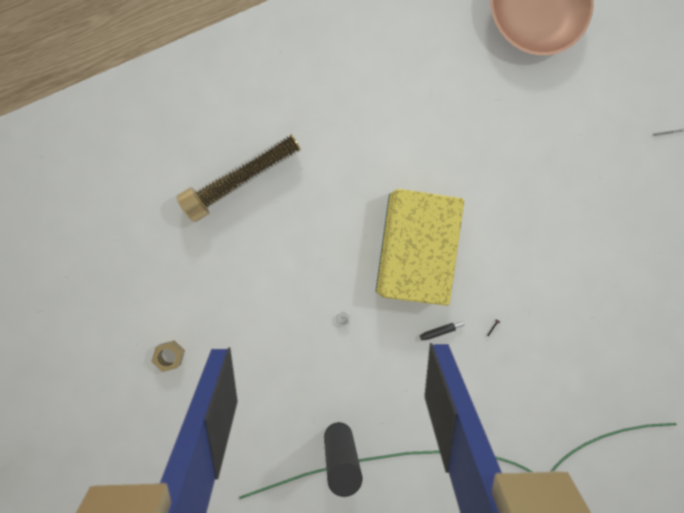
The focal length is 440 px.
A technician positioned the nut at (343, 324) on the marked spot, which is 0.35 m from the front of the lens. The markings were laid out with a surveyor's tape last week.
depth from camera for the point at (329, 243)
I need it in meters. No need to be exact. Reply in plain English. Along the camera's viewing axis, the point at (329, 243) is 0.35 m out.
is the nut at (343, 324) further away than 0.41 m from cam no
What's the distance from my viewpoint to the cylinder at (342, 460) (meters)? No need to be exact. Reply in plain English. Measured from the camera, the cylinder at (342, 460) is 0.29 m away.
